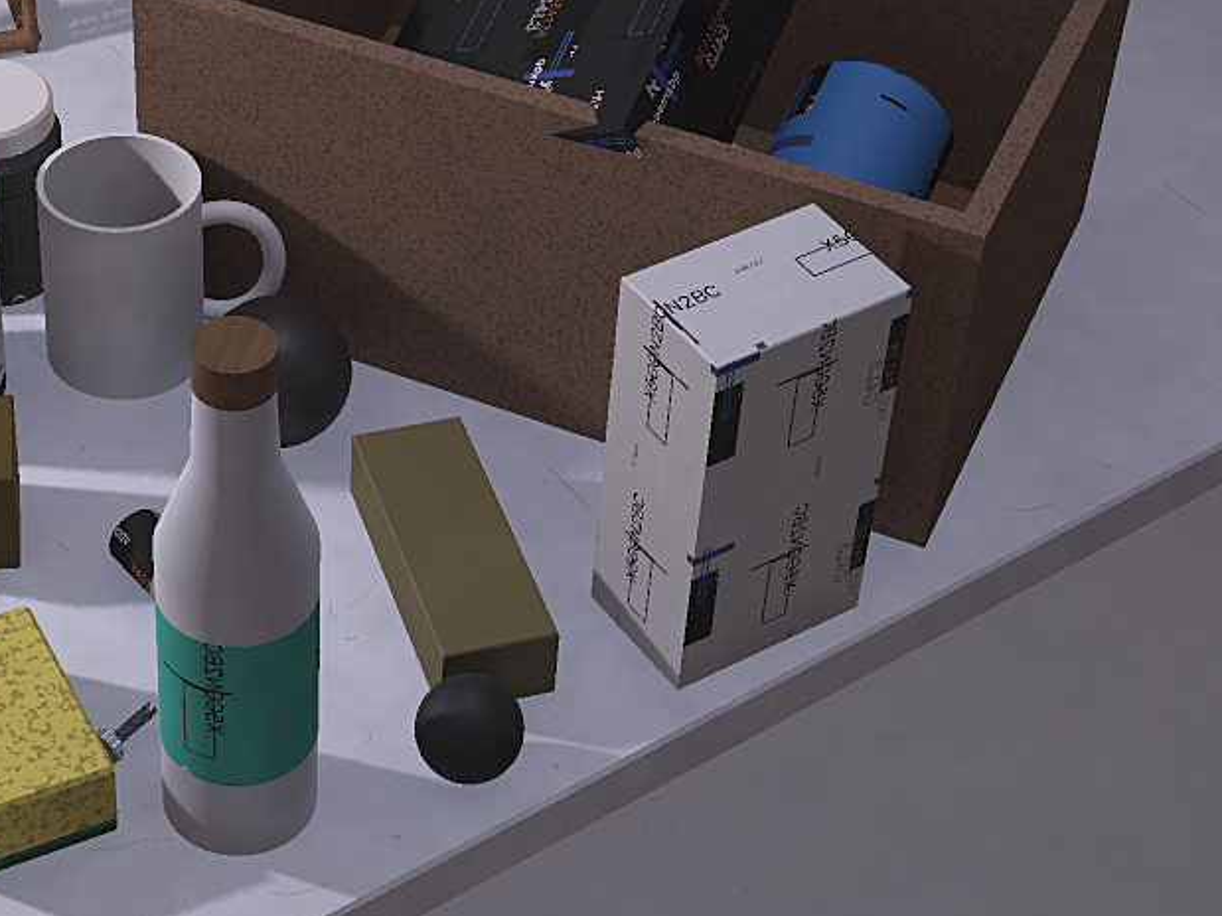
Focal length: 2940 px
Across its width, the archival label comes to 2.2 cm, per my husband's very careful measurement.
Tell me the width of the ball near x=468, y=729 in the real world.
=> 4.1 cm
